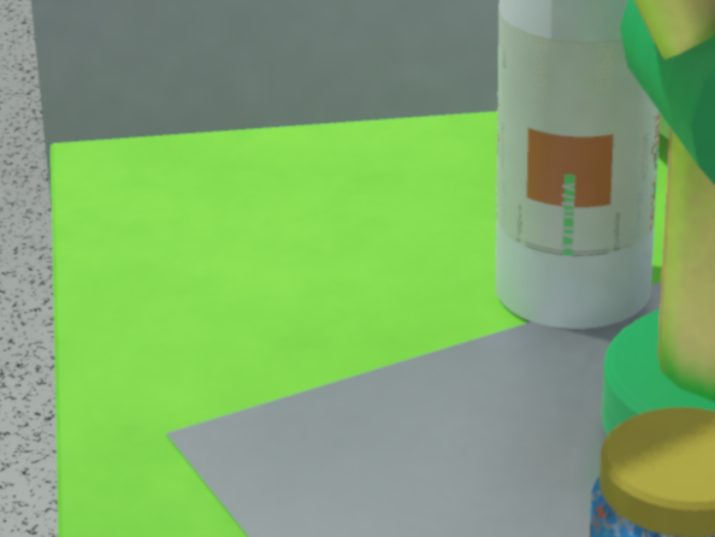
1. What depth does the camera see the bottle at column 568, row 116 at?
1.038 m
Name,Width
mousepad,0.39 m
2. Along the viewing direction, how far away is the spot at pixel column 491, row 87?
1.507 m
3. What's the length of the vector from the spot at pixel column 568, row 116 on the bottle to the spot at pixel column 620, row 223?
0.064 m
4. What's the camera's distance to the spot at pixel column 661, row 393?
0.984 m
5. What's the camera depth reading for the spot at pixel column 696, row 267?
0.952 m
